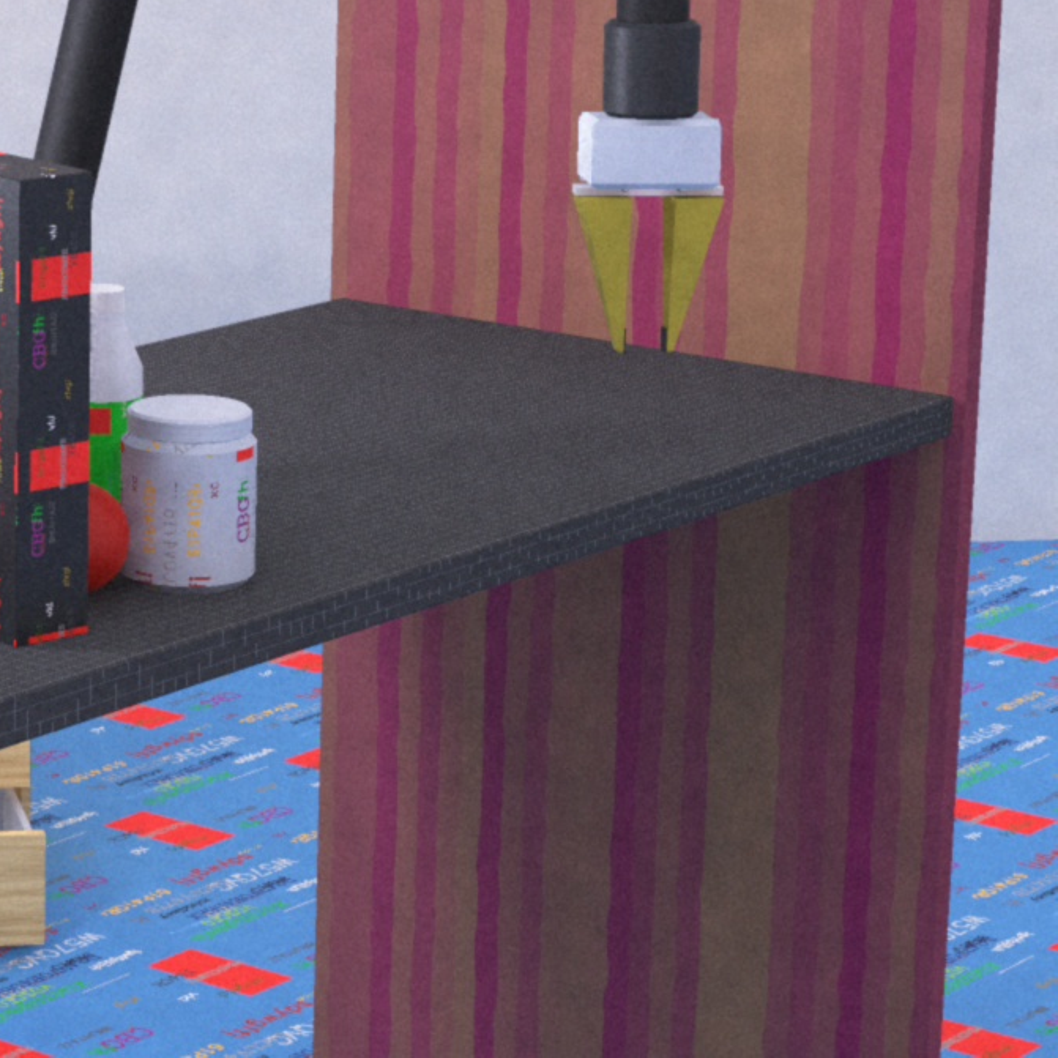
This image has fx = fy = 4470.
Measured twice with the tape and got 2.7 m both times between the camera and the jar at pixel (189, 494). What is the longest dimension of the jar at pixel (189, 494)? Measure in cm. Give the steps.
Depth = 270.0 cm, as given
Edges: (188, 394), (188, 593)
Apparent size = 593 − 394 = 199 px
Real size = depth × apparent size ÷ focal length = 270.0 × 199 ÷ 4470 = 12.0 cm
